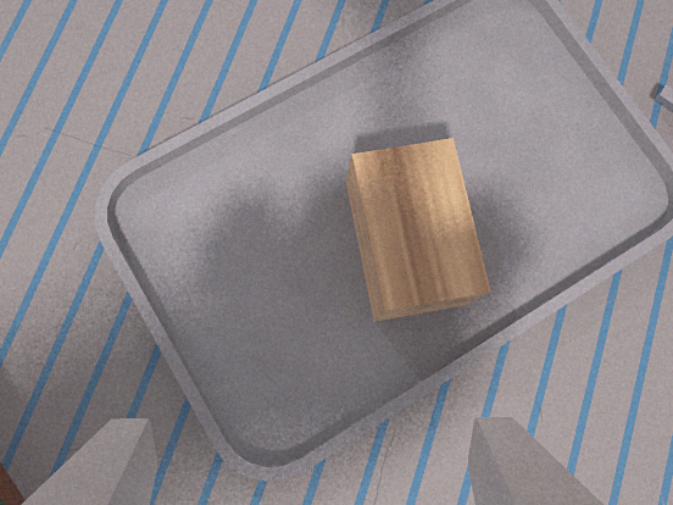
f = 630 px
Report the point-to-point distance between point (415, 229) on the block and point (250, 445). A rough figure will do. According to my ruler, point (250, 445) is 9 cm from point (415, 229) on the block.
9 cm

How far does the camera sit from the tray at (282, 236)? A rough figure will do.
~23 cm

